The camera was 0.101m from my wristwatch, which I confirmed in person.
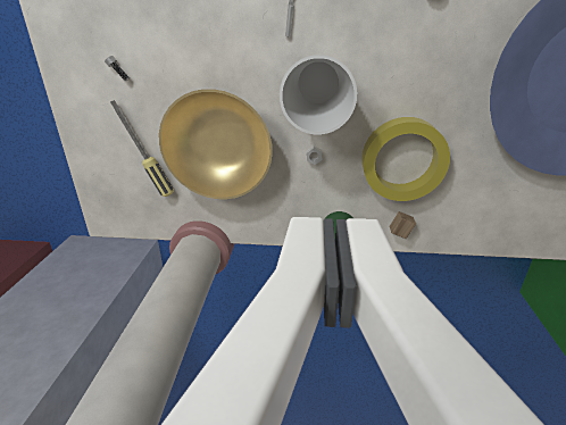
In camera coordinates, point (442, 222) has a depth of 0.499m.
